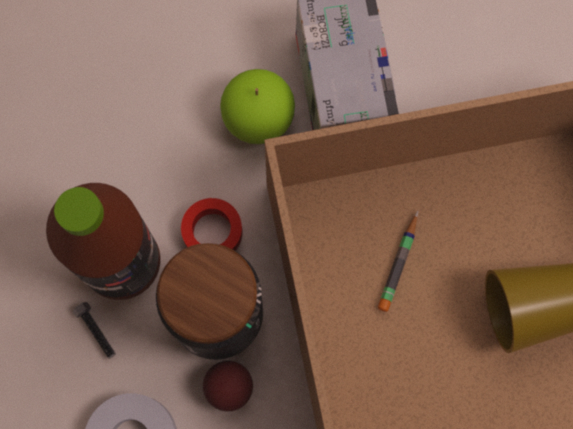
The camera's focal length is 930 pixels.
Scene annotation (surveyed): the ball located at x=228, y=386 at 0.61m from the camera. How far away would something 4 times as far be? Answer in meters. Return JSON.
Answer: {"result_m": 2.44}
